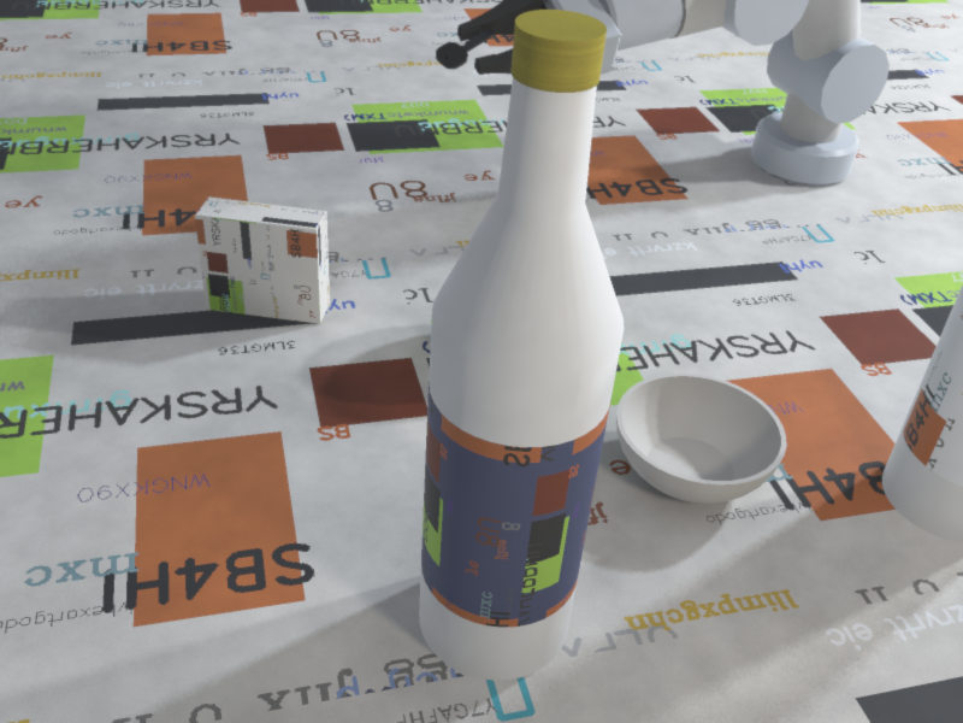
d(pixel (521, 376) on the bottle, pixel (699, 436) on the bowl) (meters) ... 0.285
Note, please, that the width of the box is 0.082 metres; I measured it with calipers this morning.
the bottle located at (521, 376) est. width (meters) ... 0.069
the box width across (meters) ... 0.082
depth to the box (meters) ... 0.646
